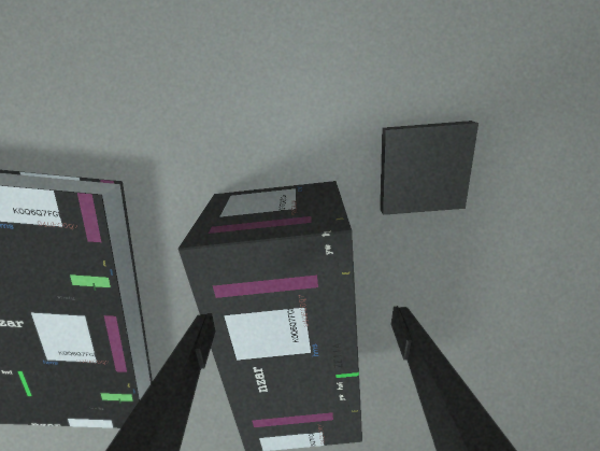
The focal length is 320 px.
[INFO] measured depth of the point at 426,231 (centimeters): 23.8
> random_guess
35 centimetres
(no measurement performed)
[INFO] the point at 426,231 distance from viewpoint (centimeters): 23.8
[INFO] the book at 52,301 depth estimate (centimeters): 23.3
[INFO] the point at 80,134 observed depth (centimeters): 20.7
